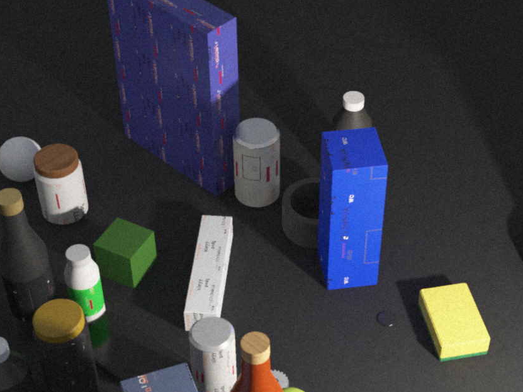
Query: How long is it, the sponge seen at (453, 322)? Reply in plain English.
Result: It's about 0.1 metres long.
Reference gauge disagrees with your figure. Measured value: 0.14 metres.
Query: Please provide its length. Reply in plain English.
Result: 0.14 metres end to end.
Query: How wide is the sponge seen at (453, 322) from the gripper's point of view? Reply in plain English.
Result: 0.09 metres
